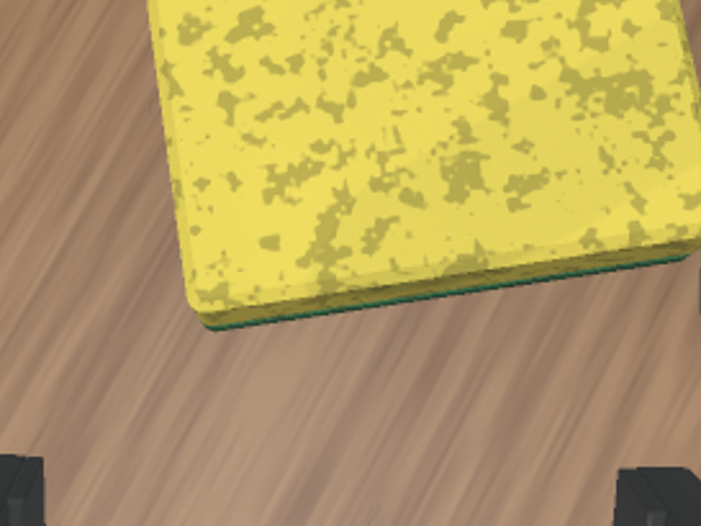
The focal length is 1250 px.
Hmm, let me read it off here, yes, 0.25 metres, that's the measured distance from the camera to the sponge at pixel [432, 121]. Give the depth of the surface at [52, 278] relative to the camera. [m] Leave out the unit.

0.27

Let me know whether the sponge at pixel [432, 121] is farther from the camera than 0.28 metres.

nope

